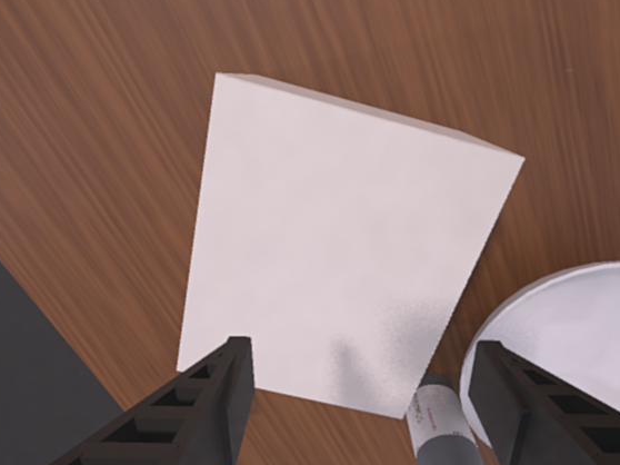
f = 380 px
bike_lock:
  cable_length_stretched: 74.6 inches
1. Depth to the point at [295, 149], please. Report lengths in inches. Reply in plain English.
It's roughly 6.8 inches from the lens.
